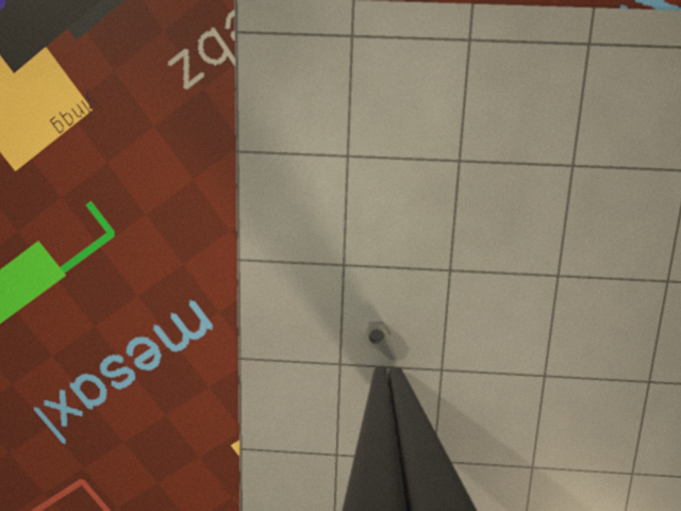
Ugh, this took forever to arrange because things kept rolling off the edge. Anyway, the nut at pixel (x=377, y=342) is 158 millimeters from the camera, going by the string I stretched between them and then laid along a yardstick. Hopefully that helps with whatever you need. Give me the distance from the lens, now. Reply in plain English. It's 158 millimeters away.
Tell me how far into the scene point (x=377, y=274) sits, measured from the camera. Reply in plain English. 156 millimeters from the camera.
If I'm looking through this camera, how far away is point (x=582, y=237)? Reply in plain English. The camera is 146 millimeters from point (x=582, y=237).
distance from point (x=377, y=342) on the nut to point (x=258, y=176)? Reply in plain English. I get 82 millimeters.
